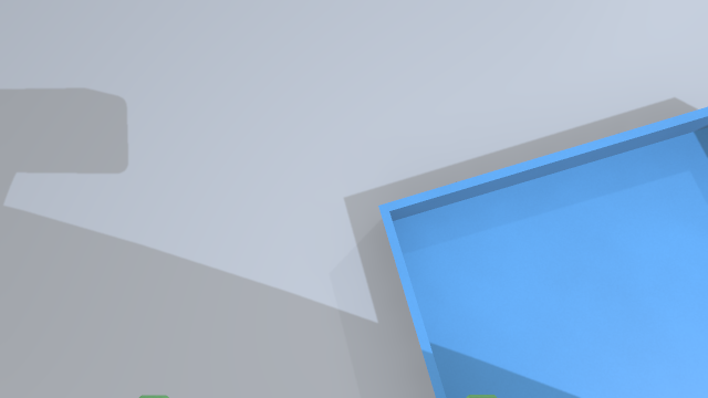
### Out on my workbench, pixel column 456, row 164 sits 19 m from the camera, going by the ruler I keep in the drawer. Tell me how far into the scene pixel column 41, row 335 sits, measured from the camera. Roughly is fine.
20 centimetres

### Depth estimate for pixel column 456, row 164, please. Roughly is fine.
It looks closer to 19 centimetres, so I'd double-check that 19 m.

